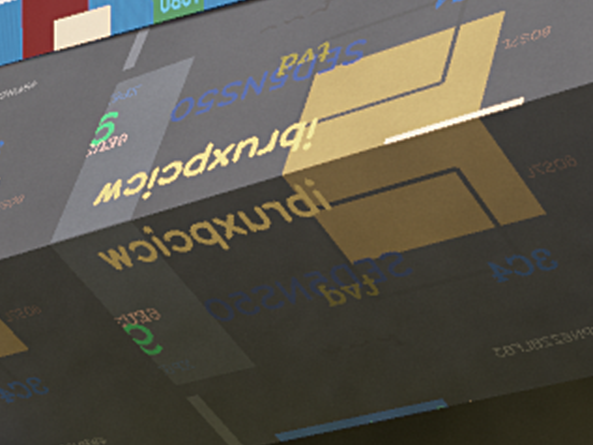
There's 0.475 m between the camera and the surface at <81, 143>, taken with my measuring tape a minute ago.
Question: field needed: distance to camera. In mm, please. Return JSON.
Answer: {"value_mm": 475}

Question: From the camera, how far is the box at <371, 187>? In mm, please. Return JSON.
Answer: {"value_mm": 415}

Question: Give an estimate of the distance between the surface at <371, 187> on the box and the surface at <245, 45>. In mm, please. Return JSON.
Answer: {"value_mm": 63}

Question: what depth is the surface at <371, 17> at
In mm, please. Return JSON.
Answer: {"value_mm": 442}

